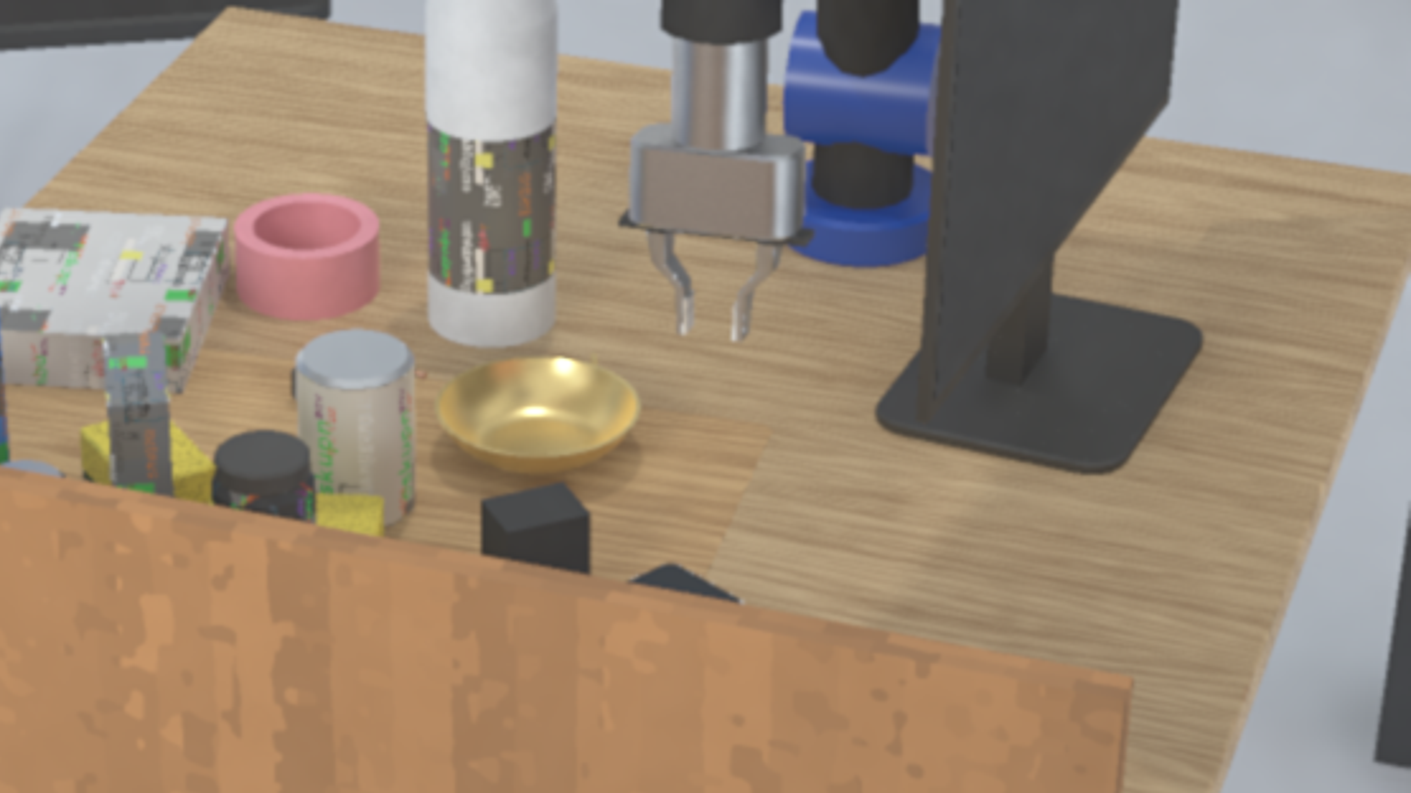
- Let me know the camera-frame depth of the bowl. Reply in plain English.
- The distance between the lens and the bowl is 2.59 m.
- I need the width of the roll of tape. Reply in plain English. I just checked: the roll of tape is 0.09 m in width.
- The roll of tape has a width of 0.09 m.
